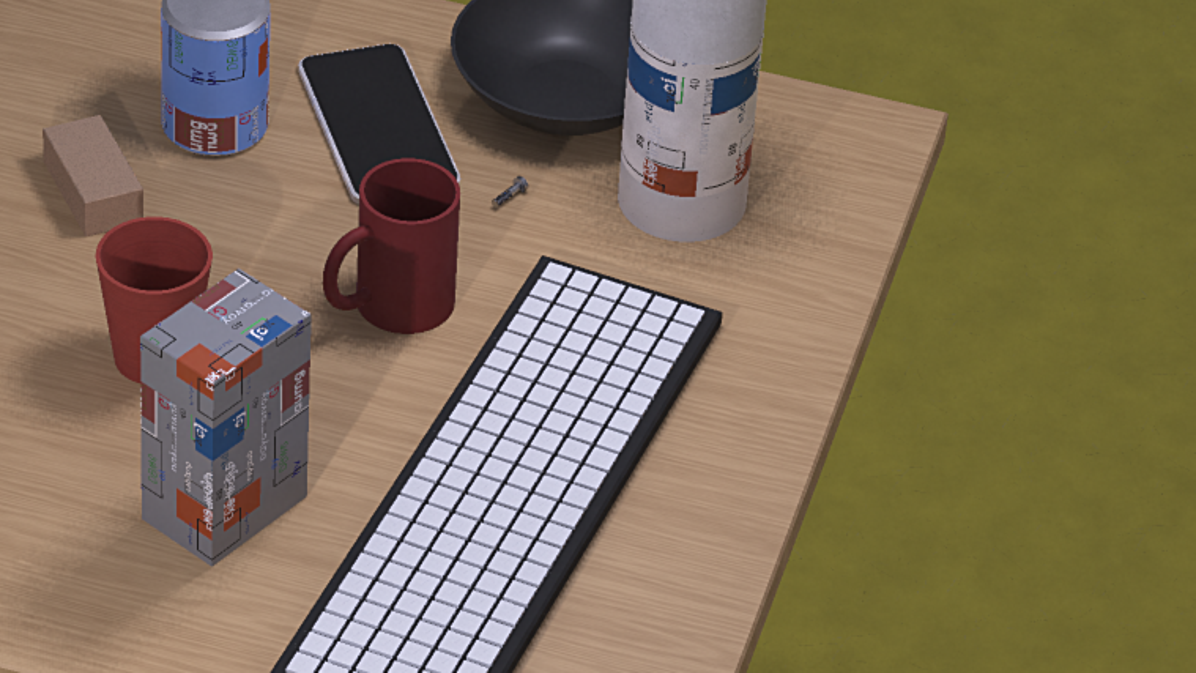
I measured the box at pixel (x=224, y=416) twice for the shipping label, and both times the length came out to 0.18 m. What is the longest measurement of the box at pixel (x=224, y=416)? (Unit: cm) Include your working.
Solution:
True size = 18.0 cm (as stated)
There's nothing to calculate: the length is 18.0 cm.
